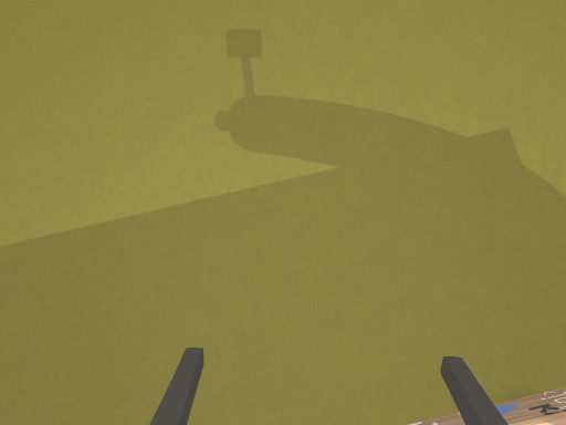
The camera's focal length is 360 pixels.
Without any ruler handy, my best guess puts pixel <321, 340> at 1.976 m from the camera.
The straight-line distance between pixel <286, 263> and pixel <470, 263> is 0.4 m.
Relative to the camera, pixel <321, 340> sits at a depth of 0.77 m.
